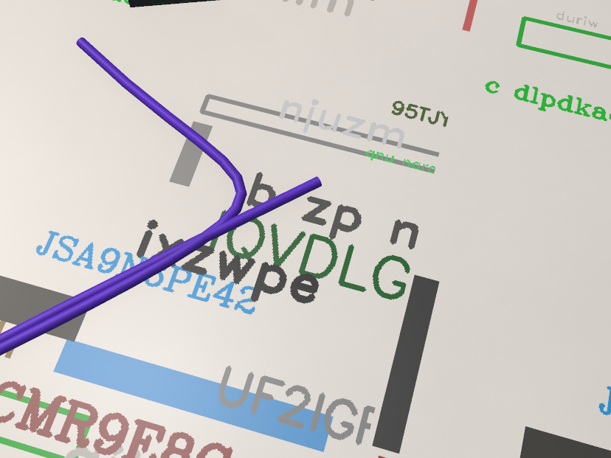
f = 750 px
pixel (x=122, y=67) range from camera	0.282 m
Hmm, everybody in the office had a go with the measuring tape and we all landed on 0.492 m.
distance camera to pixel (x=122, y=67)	0.492 m
